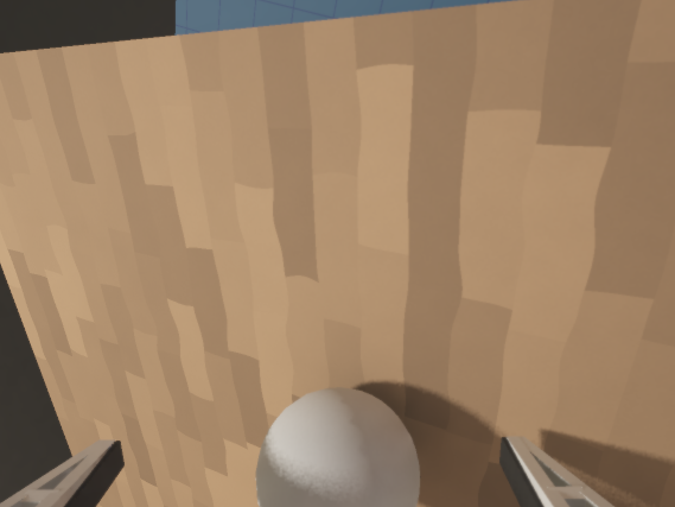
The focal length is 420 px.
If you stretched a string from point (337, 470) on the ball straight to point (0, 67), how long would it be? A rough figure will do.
Approximately 16 cm.

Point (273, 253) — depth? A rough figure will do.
Approximately 12 cm.

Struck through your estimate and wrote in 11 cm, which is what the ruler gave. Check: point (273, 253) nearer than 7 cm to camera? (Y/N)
N.

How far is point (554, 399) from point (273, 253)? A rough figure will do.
Approximately 7 cm.

